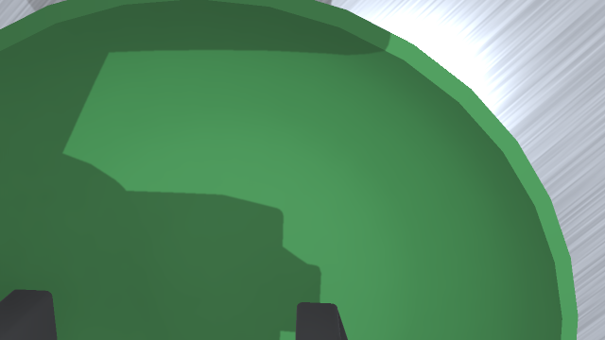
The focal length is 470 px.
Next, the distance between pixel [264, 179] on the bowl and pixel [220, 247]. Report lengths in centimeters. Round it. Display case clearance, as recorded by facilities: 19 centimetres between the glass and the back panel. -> 2
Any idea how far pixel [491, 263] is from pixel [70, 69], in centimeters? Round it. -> 10
